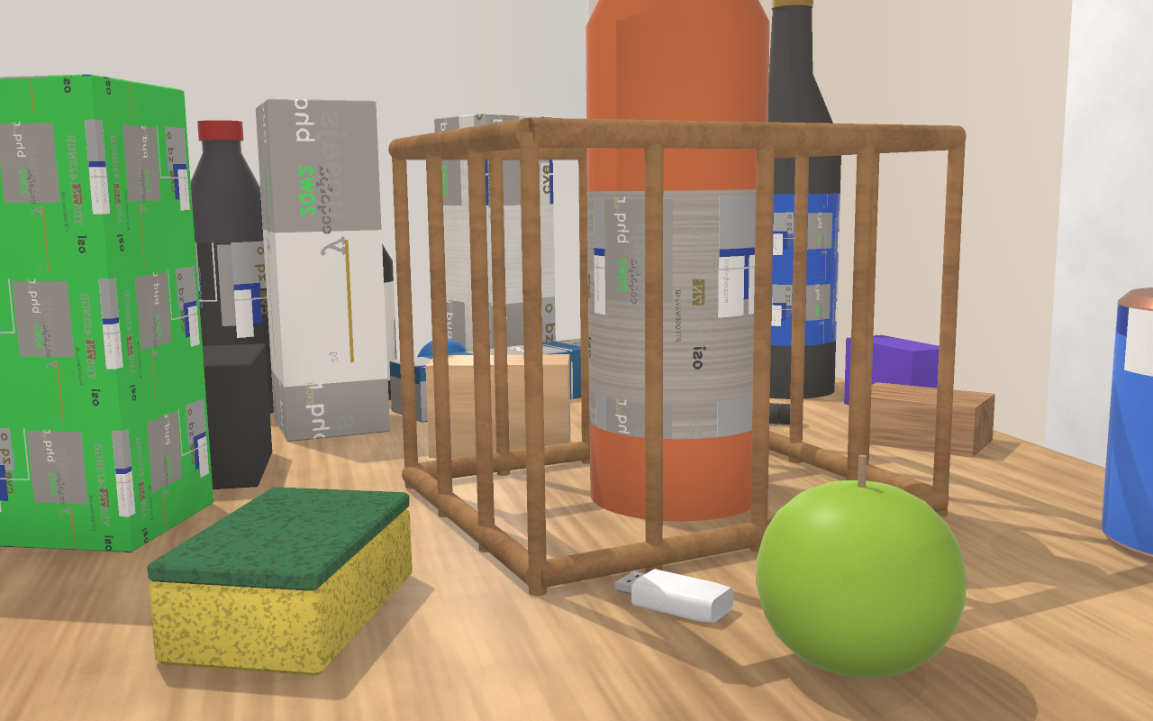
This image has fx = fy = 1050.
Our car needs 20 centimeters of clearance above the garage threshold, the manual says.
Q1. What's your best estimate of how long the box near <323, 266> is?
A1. 21 centimeters

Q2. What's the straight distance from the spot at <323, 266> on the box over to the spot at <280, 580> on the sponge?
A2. 35 centimeters

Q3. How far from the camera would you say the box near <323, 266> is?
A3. 65 centimeters

